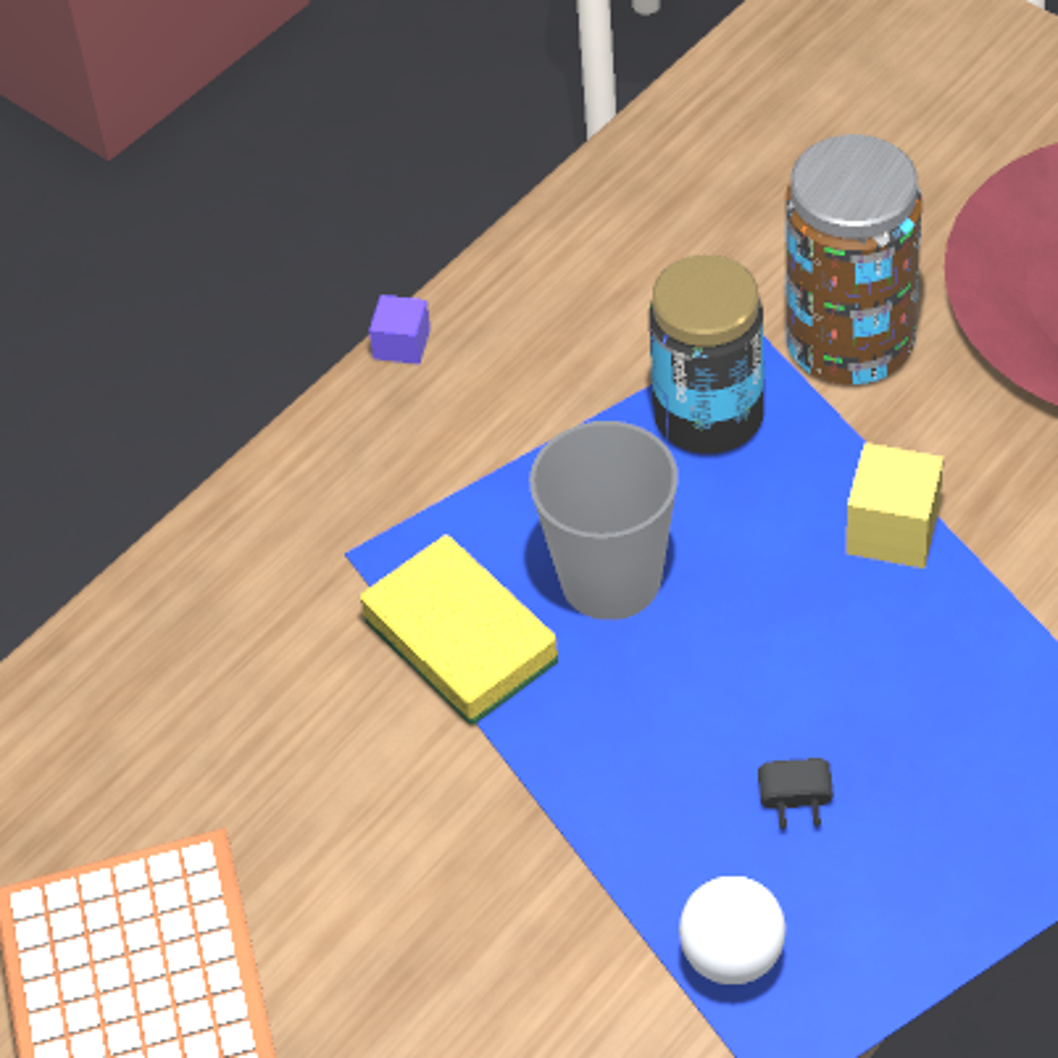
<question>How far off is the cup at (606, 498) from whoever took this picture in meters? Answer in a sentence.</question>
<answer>Measured from the camera, the cup at (606, 498) is 1.72 meters away.</answer>
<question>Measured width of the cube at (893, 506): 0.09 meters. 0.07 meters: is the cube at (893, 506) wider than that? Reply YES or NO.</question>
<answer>YES</answer>
